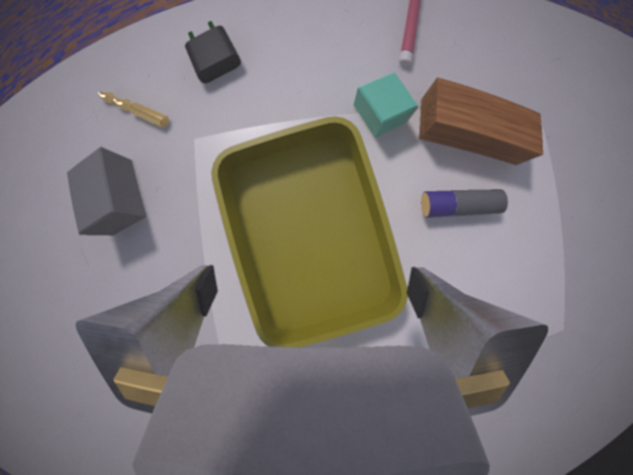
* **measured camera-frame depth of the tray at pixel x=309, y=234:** 19.9cm
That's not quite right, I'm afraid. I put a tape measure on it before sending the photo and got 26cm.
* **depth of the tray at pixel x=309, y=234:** 26cm
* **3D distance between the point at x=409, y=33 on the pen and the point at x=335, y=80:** 10.2cm
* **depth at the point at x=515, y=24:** 26.5cm
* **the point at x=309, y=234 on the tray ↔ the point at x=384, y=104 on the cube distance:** 12.9cm
